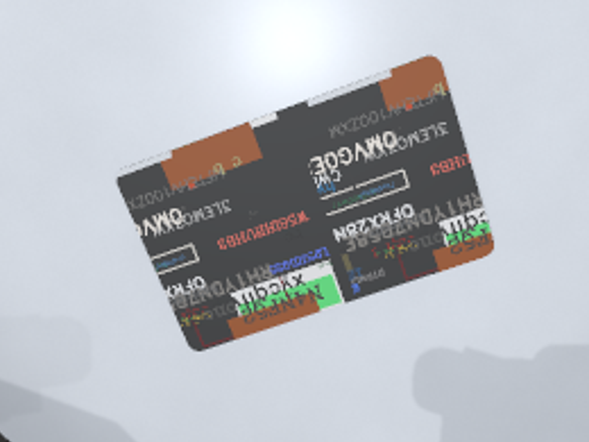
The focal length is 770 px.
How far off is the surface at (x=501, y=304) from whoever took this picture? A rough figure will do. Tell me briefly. I'd say 21 cm.
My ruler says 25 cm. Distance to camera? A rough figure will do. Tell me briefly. The depth is 25 cm.
